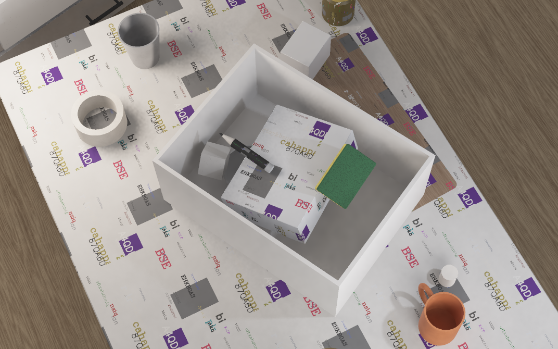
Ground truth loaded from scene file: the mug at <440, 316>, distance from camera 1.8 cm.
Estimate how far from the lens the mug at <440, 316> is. I think there's been a mix-up: it looks like 1.77 m, not 1.8 cm.
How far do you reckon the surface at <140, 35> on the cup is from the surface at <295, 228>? 0.57 m
